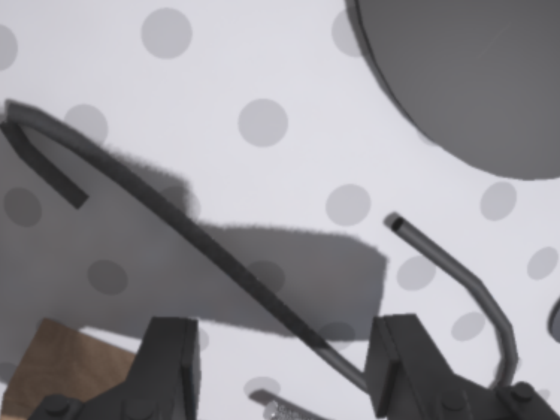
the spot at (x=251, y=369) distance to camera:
12.8 centimeters.
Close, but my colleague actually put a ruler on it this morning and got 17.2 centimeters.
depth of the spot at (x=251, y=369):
17.2 centimeters.
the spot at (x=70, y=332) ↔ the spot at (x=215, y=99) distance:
9.7 centimeters.
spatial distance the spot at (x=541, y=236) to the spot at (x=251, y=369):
11.4 centimeters.
